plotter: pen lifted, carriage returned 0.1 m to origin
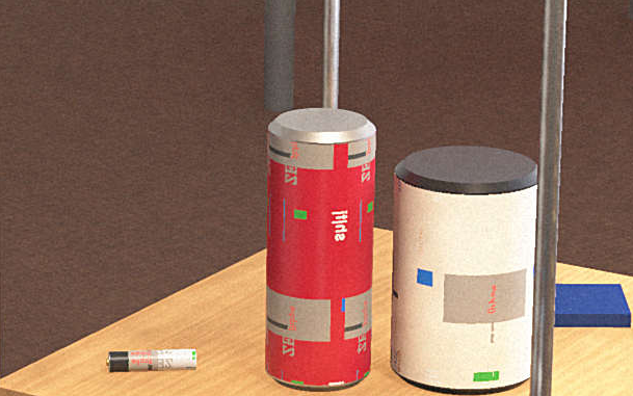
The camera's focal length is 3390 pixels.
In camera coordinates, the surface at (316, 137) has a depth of 1.6 m.
